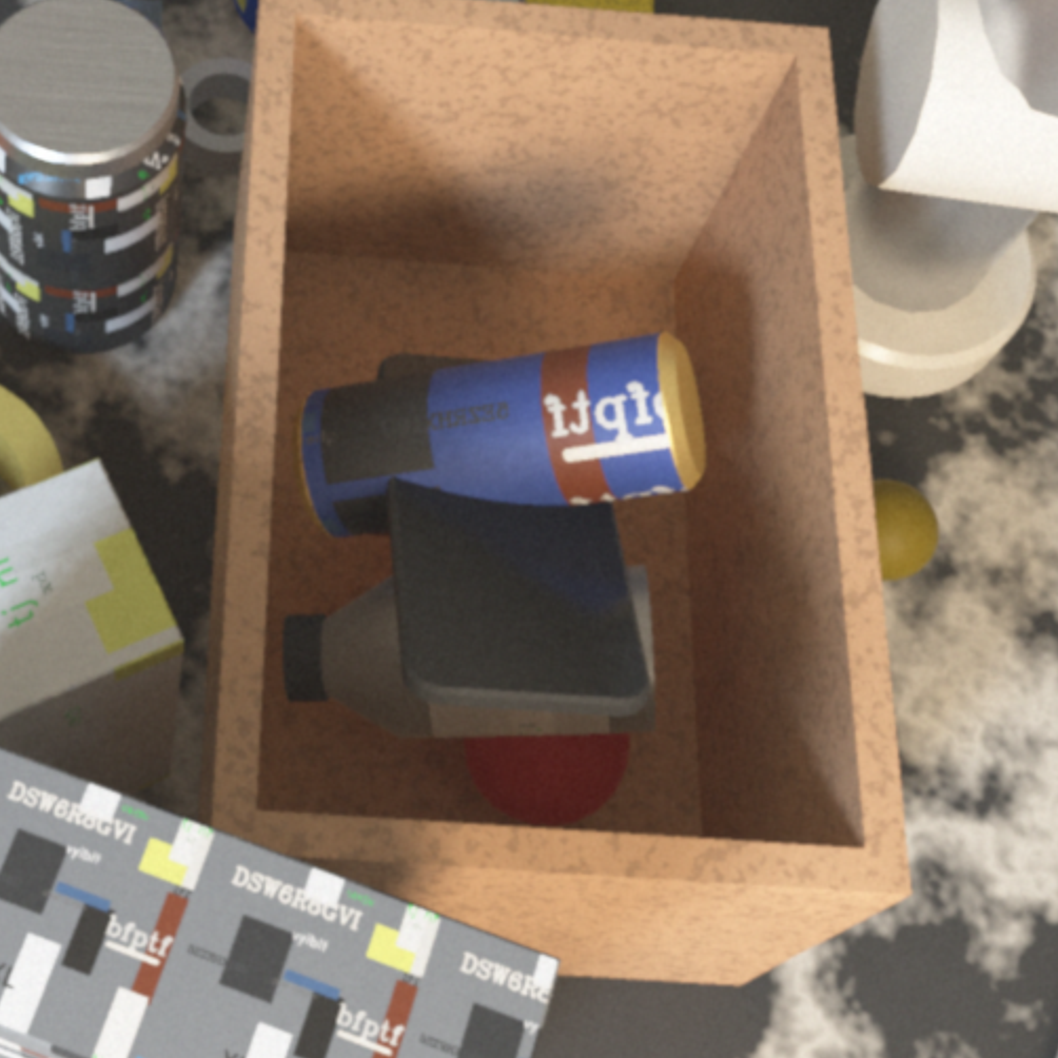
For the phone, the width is 7.7 cm.
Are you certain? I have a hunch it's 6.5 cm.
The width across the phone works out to 7.7 cm.
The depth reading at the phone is 62.5 cm.
